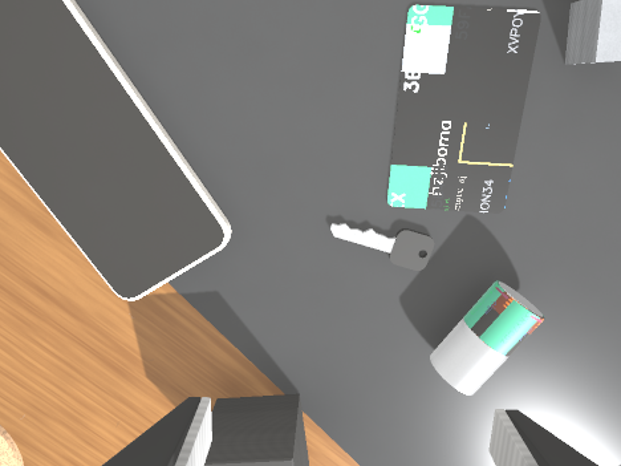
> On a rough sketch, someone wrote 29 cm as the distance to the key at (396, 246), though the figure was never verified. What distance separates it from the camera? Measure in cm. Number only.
22
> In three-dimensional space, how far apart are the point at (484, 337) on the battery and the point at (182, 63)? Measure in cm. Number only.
18
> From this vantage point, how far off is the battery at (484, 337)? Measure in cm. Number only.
21
